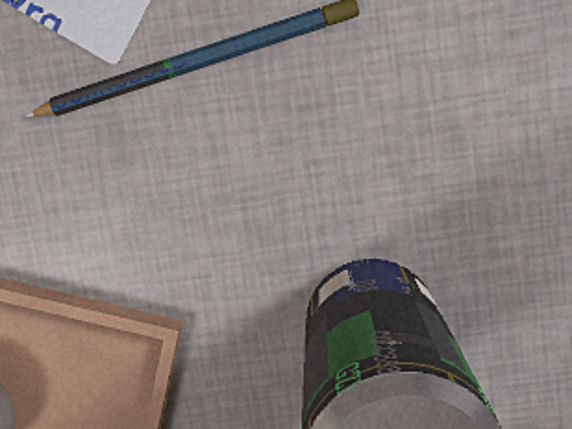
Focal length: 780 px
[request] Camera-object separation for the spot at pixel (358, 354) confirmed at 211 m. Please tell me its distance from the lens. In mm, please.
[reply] I think there's been a mix-up: it looks like 211 mm, not 211 m.
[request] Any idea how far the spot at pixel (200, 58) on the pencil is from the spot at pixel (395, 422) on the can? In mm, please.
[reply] 168 mm.
